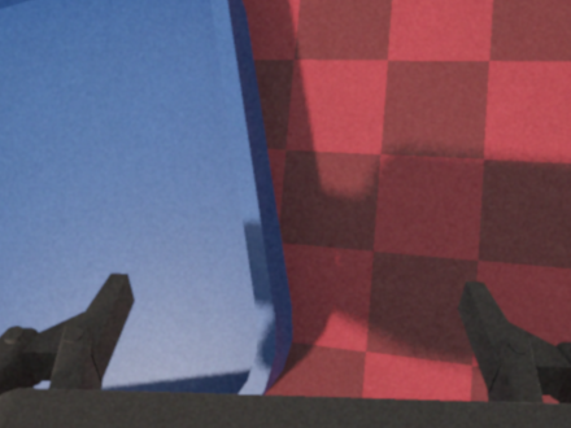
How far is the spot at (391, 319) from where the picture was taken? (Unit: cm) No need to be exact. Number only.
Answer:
19
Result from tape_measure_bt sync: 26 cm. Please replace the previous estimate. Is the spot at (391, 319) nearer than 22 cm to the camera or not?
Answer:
no
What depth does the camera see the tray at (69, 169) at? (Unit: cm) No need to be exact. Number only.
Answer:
30
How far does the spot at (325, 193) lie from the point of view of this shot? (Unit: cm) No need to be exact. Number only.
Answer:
27
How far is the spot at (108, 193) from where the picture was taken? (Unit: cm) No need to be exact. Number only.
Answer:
30
